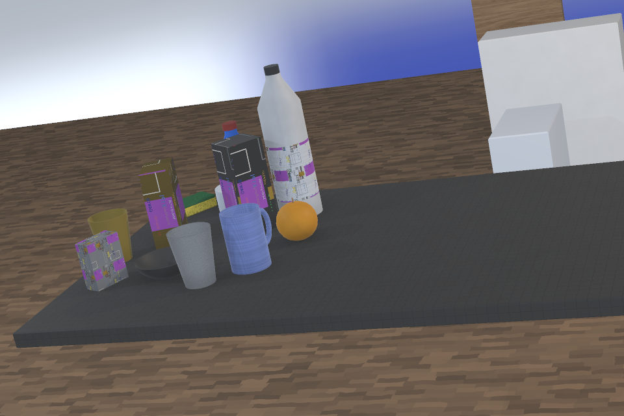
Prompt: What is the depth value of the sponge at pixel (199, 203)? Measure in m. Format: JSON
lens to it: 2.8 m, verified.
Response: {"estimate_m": 2.8}

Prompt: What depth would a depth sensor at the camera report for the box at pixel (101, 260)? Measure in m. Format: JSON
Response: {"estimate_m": 2.41}

